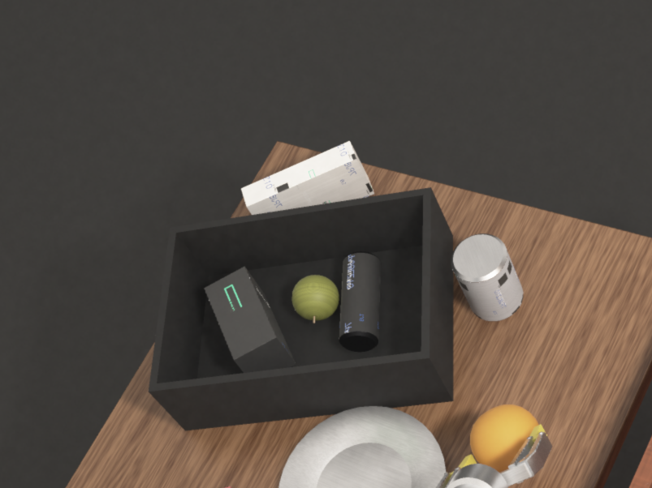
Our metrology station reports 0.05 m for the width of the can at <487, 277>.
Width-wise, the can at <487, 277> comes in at 0.05 m.
